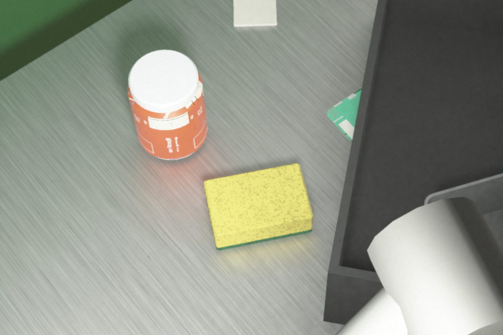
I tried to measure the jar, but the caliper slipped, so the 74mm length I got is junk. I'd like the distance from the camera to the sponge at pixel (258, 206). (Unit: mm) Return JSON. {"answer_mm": 1033}
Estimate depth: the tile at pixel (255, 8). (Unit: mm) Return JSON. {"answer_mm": 1205}
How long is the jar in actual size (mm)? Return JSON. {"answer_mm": 123}
